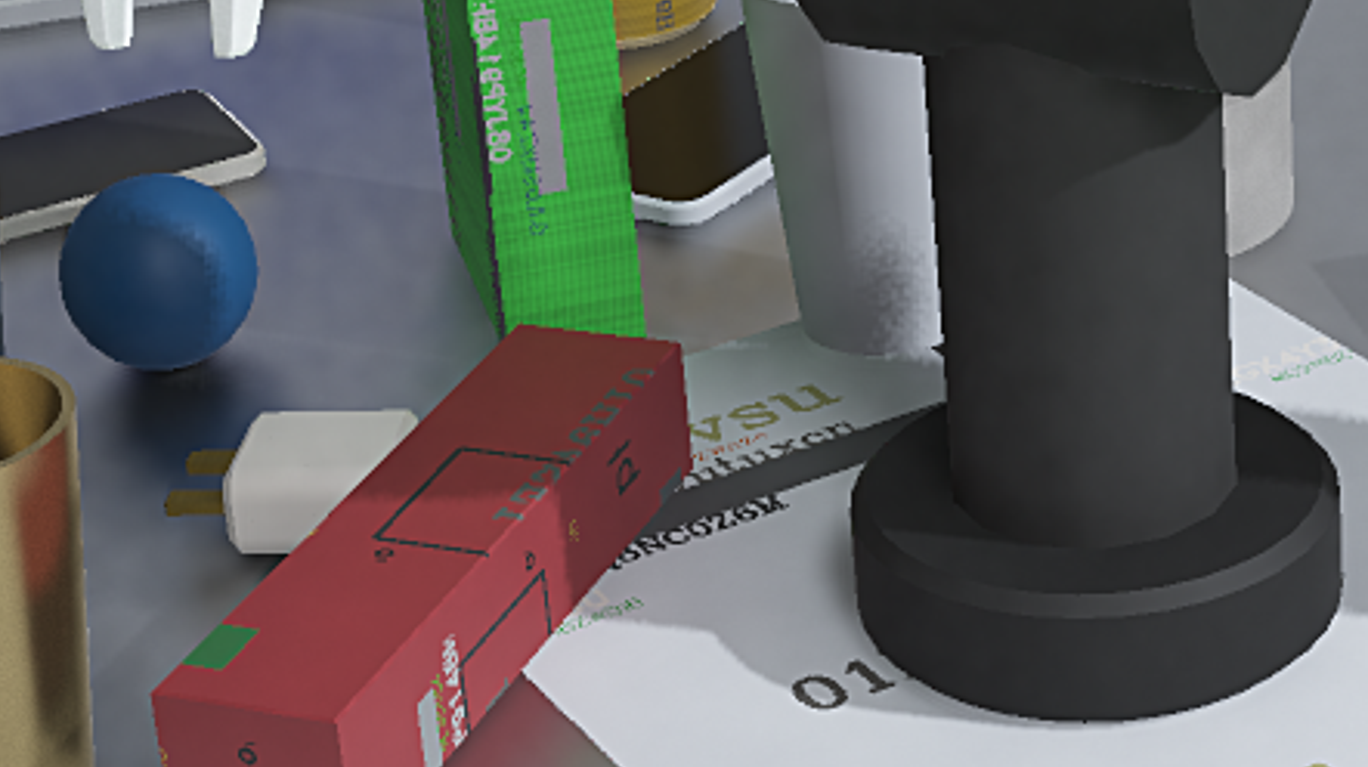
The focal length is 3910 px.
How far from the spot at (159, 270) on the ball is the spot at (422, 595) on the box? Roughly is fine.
21cm.
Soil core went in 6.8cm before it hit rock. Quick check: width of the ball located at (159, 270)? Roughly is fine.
5cm.
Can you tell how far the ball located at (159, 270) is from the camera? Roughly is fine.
110cm.
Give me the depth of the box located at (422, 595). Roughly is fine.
92cm.
